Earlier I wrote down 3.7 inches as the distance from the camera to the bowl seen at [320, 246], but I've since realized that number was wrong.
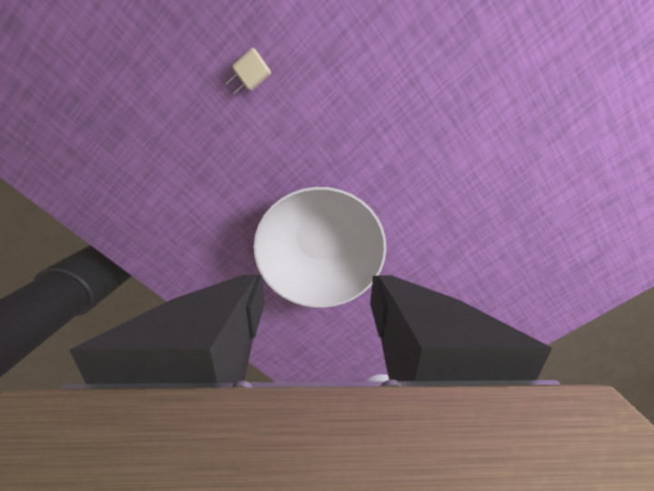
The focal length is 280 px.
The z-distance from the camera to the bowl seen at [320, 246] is 17.3 inches.
